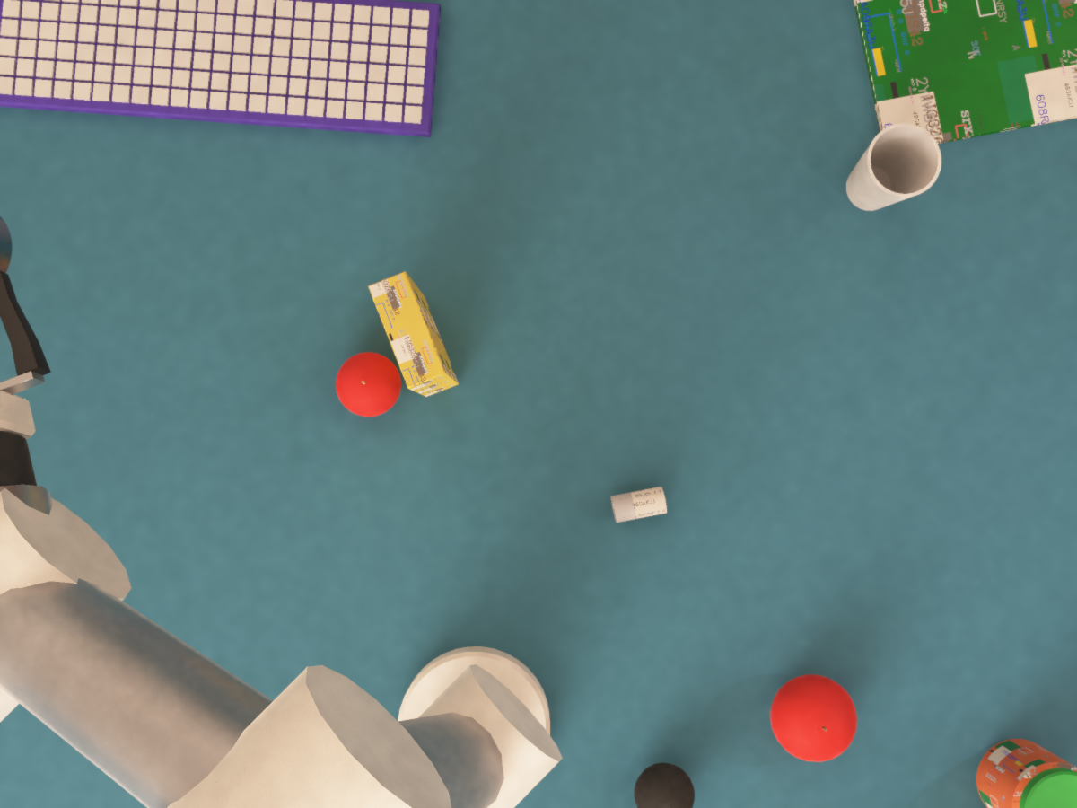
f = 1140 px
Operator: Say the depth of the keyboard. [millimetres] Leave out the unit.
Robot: 1111
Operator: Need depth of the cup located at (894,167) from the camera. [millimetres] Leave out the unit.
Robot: 1101
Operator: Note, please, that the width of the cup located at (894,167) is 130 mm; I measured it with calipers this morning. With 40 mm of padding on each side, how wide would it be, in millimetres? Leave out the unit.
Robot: 210
